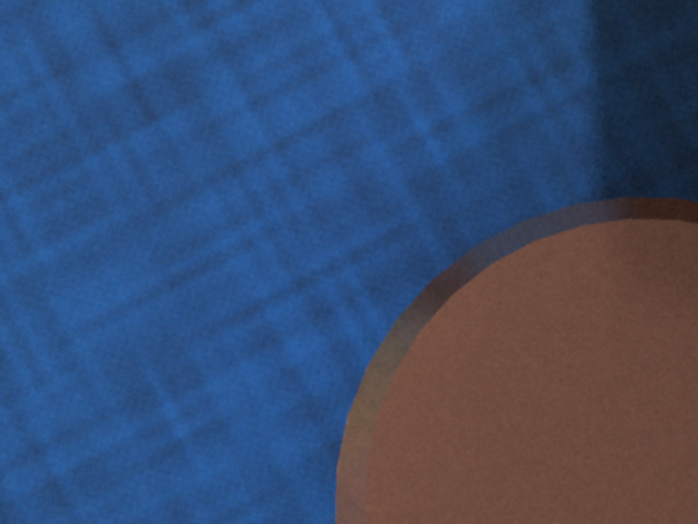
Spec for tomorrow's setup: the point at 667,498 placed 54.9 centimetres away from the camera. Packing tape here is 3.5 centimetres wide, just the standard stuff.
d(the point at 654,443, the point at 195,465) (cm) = 7.3
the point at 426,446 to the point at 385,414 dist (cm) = 0.7
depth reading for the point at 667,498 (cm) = 66.3
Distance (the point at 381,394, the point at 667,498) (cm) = 4.1
